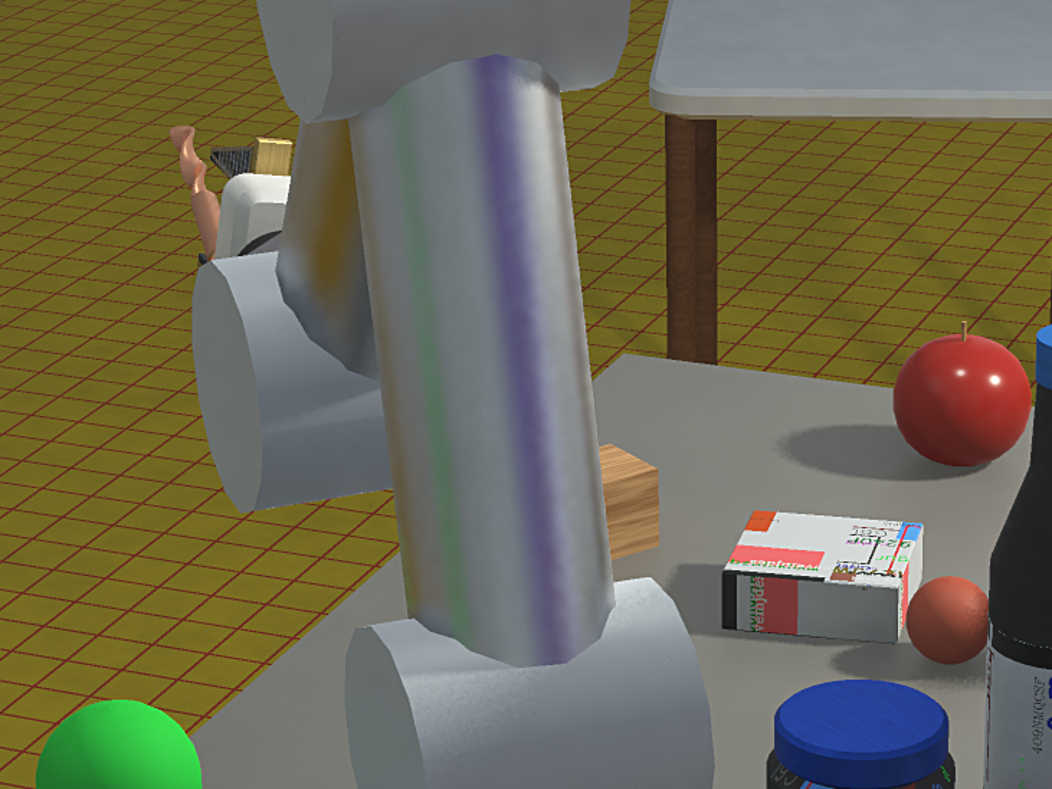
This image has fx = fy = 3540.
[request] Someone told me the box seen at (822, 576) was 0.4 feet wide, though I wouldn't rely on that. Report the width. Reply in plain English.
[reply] Looks like 0.3 feet.
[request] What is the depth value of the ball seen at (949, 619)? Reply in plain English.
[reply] Its depth is about 5.2 feet.
